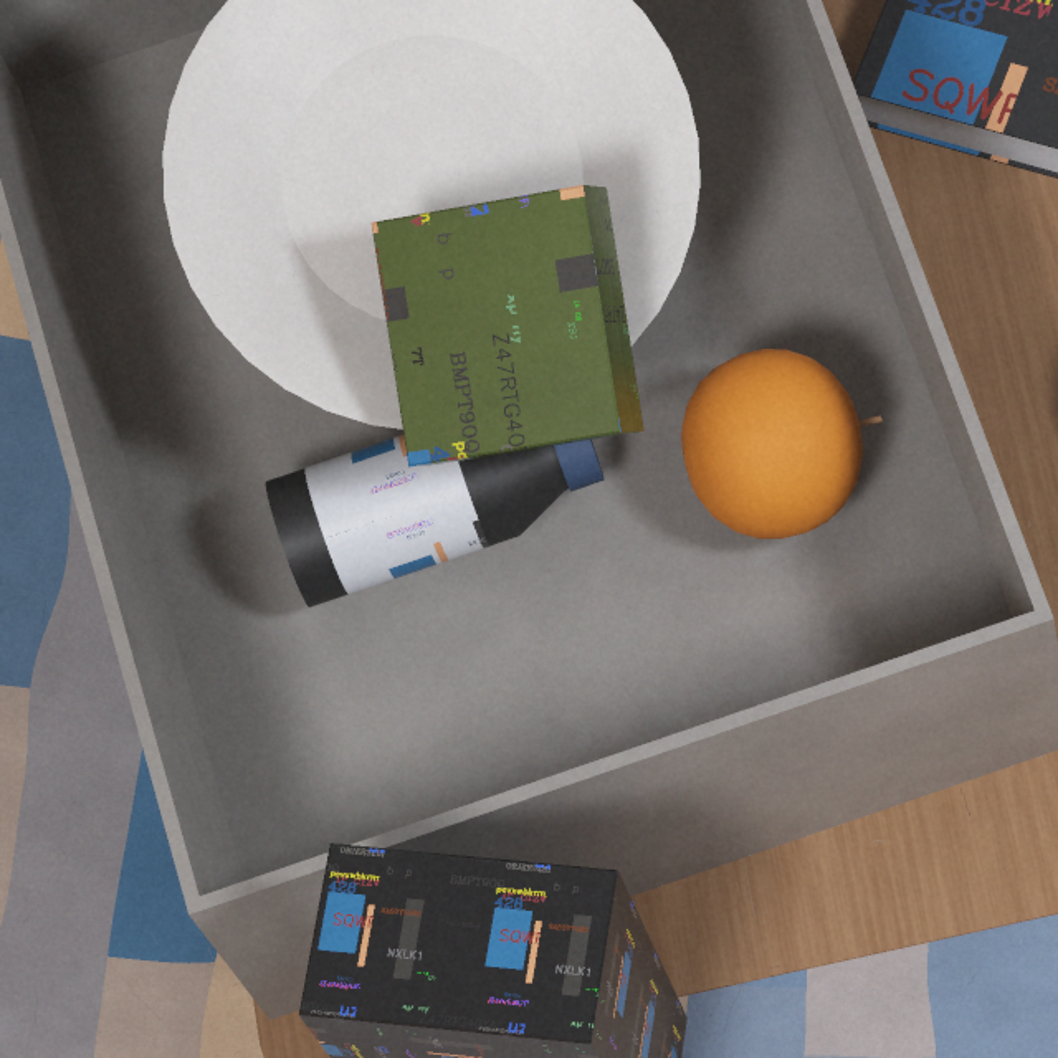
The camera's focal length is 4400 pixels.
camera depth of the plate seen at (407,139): 157 centimeters
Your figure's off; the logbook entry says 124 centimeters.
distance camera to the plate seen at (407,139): 124 centimeters
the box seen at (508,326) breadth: 6 centimeters
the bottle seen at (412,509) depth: 124 centimeters
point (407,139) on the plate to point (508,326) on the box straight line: 8 centimeters
